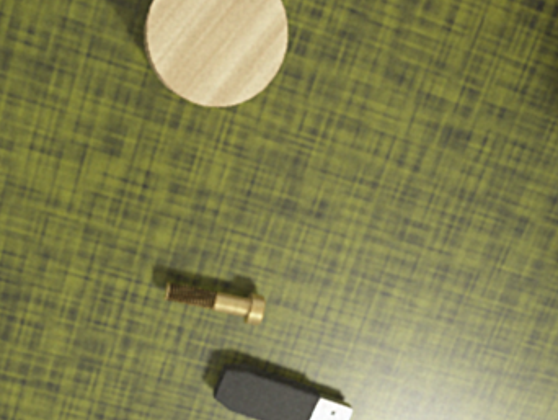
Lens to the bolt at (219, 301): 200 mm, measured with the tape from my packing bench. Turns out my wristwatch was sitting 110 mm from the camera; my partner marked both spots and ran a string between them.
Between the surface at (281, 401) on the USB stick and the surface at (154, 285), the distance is 47 mm.
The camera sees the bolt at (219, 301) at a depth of 200 mm.
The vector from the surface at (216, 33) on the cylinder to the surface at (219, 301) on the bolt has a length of 69 mm.
